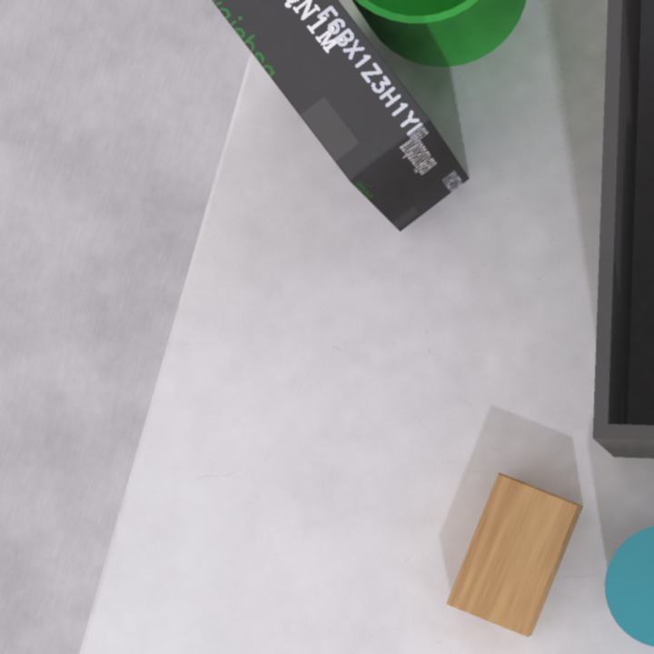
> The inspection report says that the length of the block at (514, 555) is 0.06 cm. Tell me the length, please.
0.06 cm can't be right. It looks like about 0.06 m.
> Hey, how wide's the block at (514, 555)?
approximately 0.04 m
